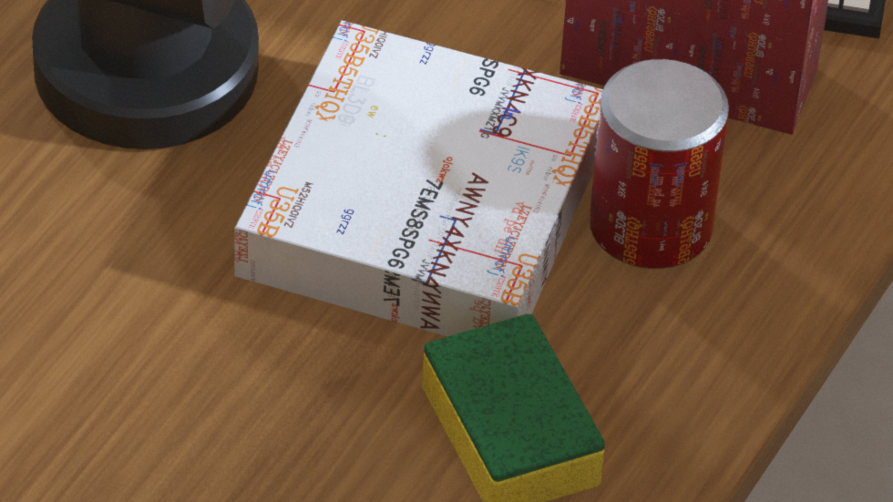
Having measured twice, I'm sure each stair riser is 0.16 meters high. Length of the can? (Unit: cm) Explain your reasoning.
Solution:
Distance ≈ 226.3 cm
Edge pixels: (646, 268), (669, 60)
Span in pixels = sqrt((669 - 646)^2 + (268 - 60)^2) = 209 px
Focal length ≈ 3850 px
Actual span = distance * span in pixels / focal length = 226.3 * 209 / 3850 = 12.3 cm
